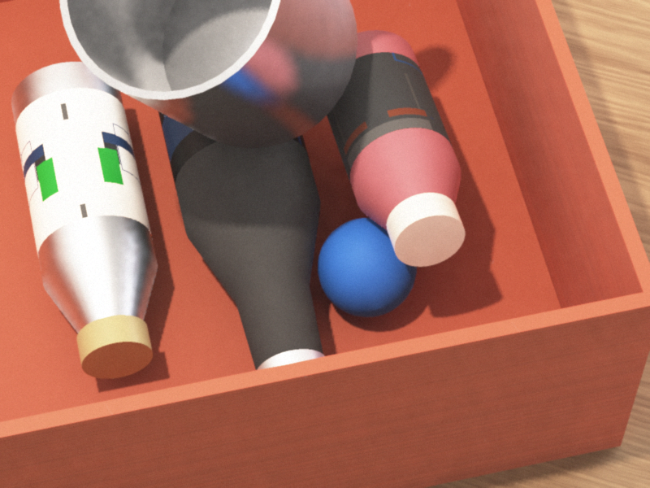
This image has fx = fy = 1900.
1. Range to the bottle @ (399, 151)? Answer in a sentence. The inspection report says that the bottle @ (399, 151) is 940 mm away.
The stated value is 940 mm.
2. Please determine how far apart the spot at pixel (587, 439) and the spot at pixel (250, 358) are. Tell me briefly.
178 mm
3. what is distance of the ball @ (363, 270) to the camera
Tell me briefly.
Depth: 959 mm.
